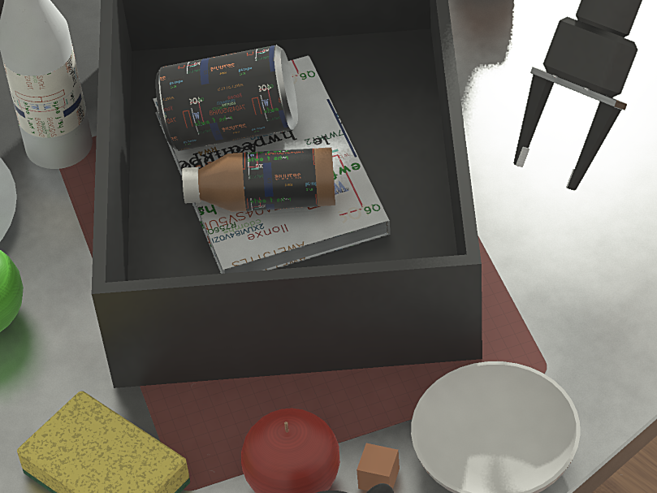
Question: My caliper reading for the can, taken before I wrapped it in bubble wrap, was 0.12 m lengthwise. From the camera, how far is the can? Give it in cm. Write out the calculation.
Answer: Actual size = 12.0 cm (as stated)
Opposite edges: (158, 111), (293, 85)
Apparent size = √((293 - 158)² + (111 - 85)²) = 137 px
Focal length ≈ 2070 px
Depth = focal length · actual size / apparent size = 2070 · 12.0 / 137 = 181.3 cm
